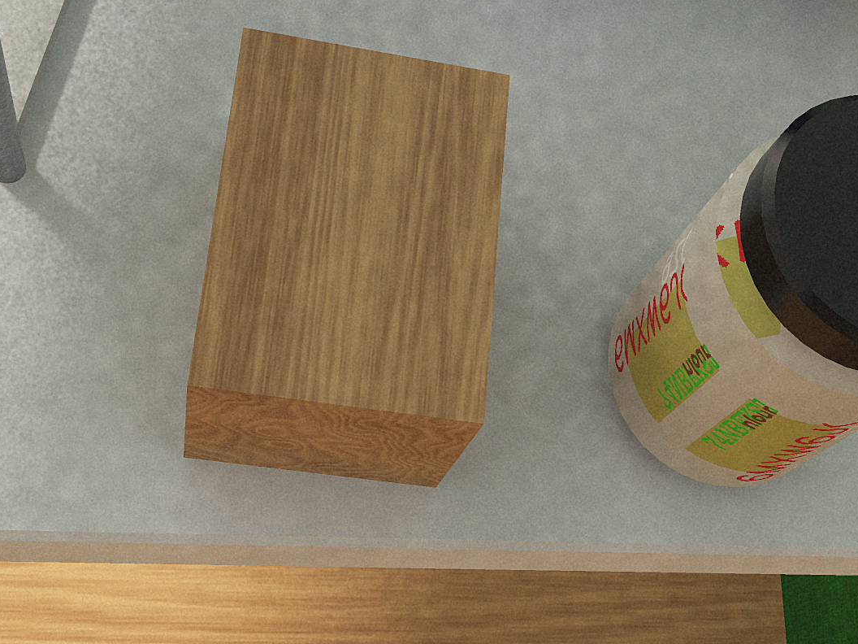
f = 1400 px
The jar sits 26.8 cm from the camera.
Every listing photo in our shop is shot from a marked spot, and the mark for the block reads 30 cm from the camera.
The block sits 30 cm from the camera.
